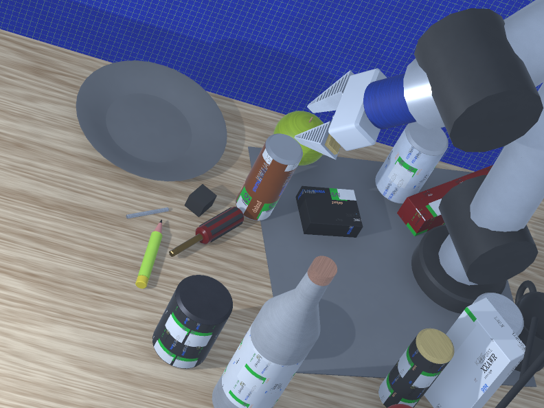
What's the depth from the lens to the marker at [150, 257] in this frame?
~6.9 ft
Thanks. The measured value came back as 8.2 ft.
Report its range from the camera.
8.2 ft
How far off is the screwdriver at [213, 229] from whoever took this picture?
~8.4 ft
